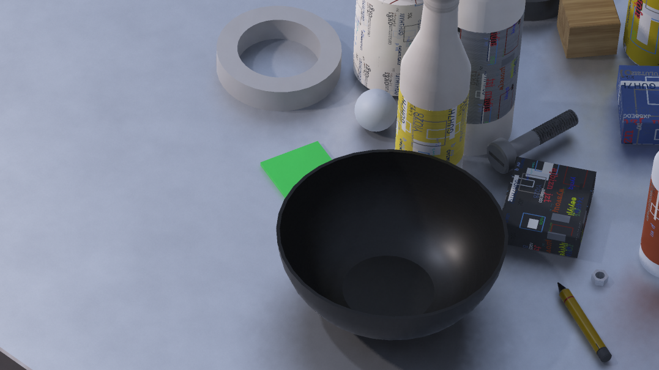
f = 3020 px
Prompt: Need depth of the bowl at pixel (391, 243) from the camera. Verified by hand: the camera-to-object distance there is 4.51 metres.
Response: 4.51 metres.

